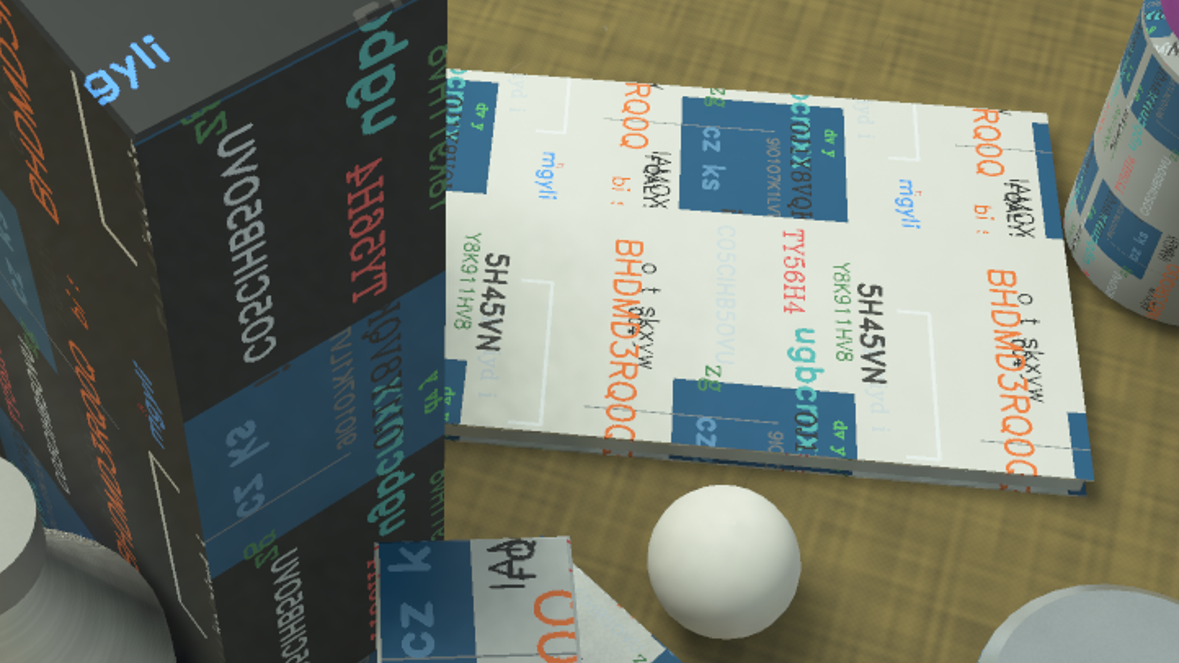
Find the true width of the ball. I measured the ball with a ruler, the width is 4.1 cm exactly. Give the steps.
Real size ≈ 4.1 cm (as stated)
Answer: 4.1 cm
